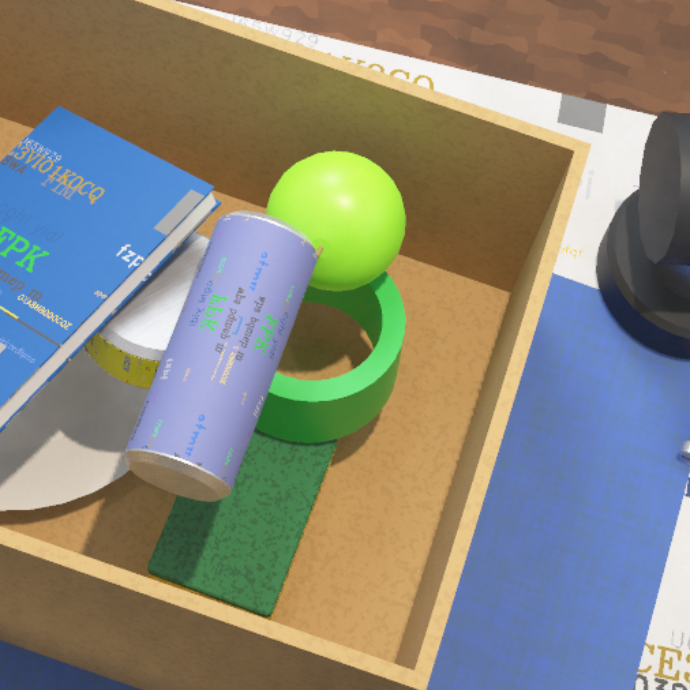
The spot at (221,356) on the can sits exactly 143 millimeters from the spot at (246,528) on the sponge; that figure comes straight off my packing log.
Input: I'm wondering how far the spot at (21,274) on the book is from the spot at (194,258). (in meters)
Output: I get 0.088 metres.
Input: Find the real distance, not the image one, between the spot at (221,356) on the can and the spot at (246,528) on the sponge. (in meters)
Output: 0.143 metres
